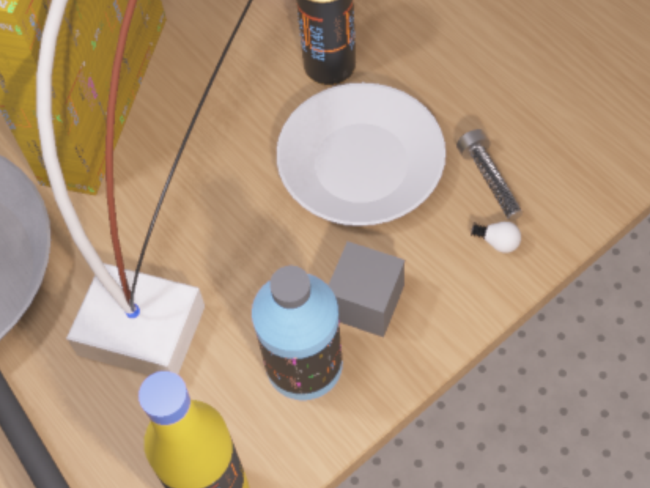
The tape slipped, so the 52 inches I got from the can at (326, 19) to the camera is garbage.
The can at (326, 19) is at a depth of 39.3 inches.
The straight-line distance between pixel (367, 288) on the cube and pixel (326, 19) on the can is 10.1 inches.
